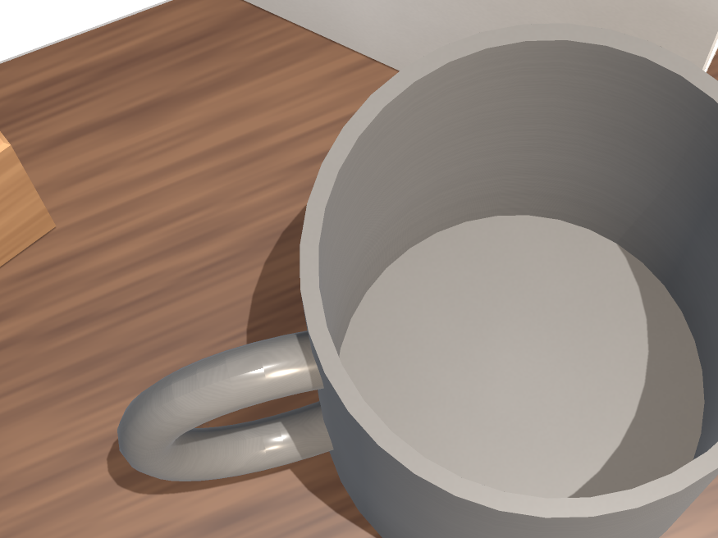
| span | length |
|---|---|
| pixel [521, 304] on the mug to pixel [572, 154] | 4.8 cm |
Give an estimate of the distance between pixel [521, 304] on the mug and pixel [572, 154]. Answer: 4.8 cm
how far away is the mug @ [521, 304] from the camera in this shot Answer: 42.8 cm
